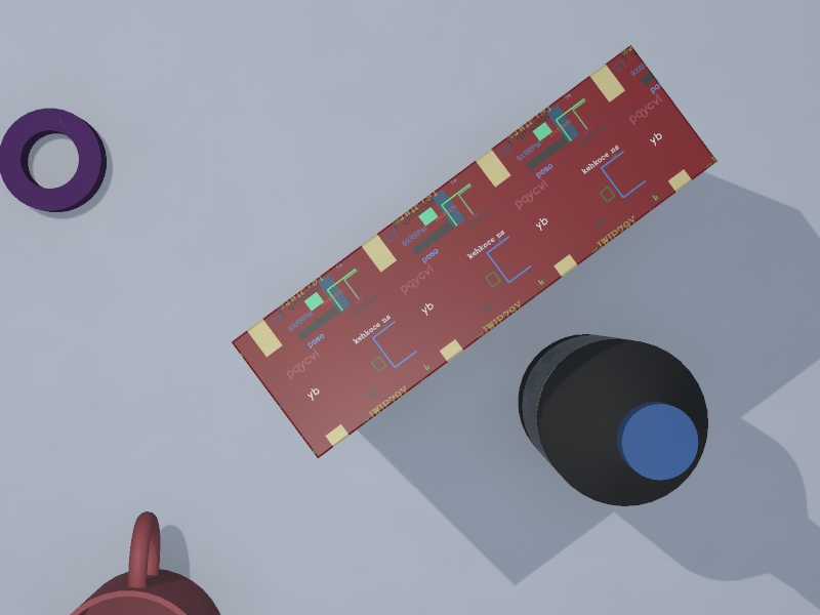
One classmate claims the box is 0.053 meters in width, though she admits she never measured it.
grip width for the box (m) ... 0.058
